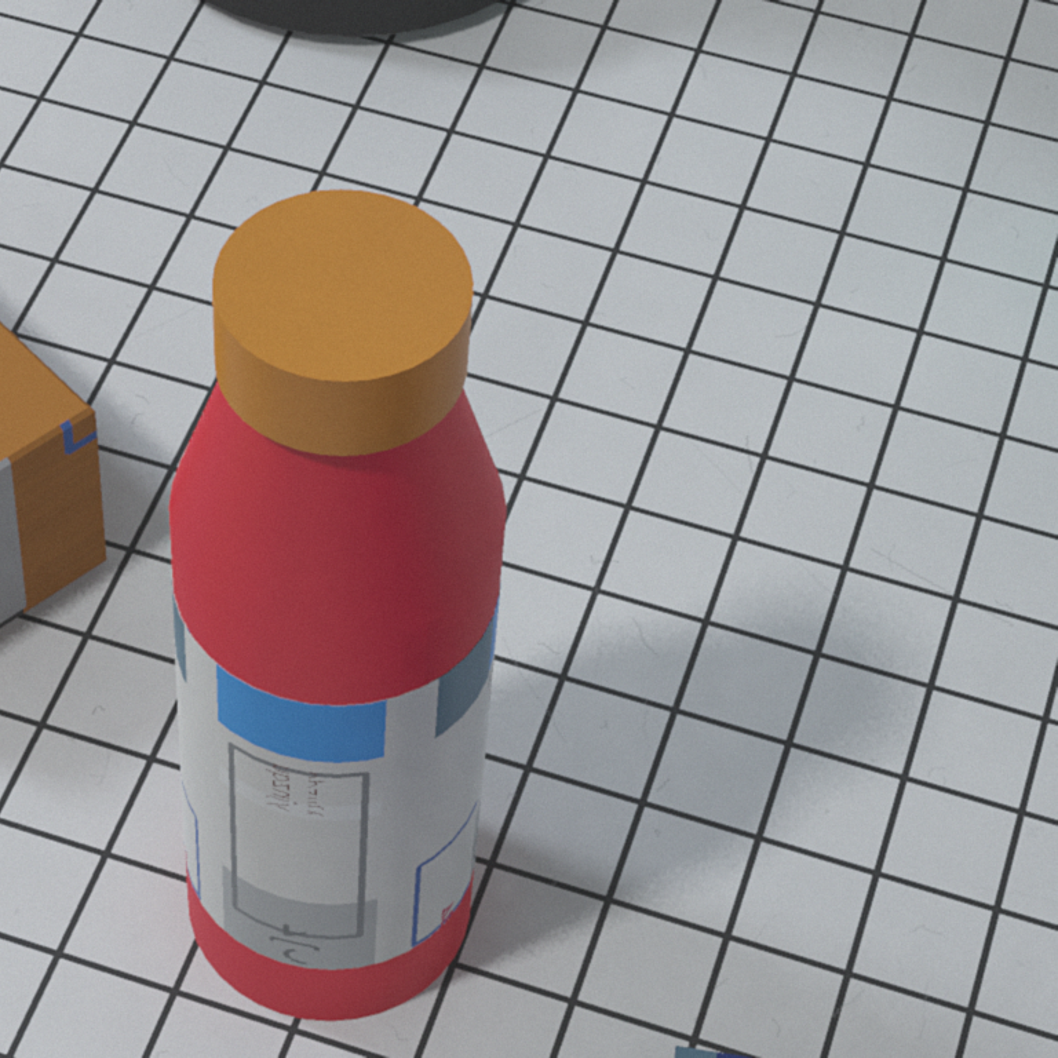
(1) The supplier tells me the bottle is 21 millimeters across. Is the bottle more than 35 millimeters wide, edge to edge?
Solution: No
